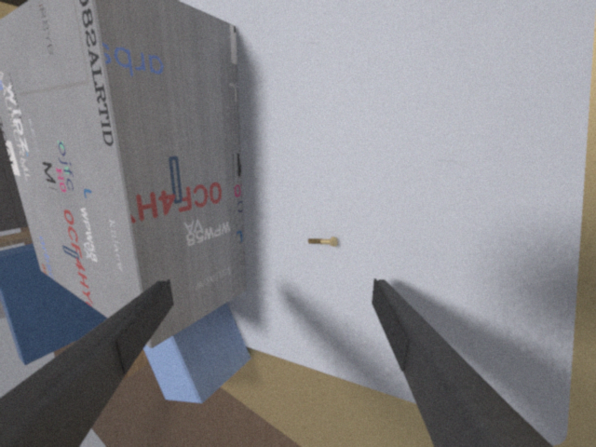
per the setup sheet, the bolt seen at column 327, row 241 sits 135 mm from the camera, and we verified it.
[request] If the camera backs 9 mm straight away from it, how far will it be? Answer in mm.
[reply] 144
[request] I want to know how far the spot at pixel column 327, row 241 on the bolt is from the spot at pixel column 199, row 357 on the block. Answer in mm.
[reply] 107
